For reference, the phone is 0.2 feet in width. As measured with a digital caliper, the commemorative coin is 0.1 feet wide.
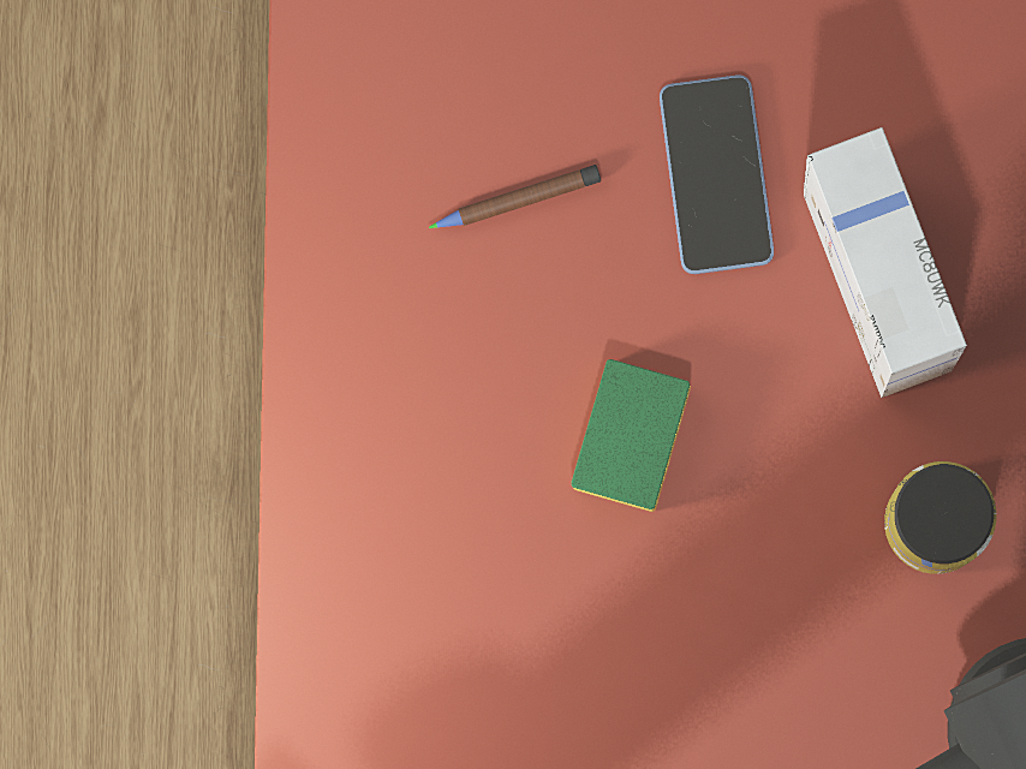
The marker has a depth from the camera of 7.9 feet.
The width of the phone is 0.2 feet.
